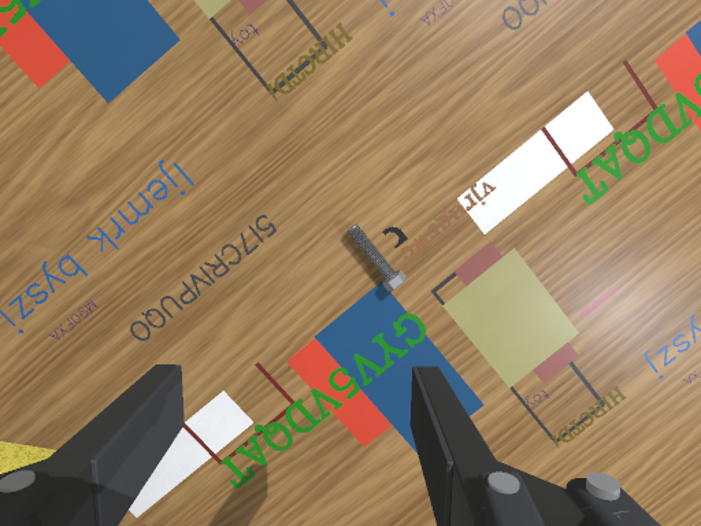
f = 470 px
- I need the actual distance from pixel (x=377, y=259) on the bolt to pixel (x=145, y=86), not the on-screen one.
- approx 124 mm
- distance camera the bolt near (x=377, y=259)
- That's 214 mm.
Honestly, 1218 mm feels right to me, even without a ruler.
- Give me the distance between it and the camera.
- I'd say 214 mm.
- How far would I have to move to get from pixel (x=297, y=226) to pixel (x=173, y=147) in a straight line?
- About 64 mm apart.
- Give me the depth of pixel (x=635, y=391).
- It's about 239 mm away.
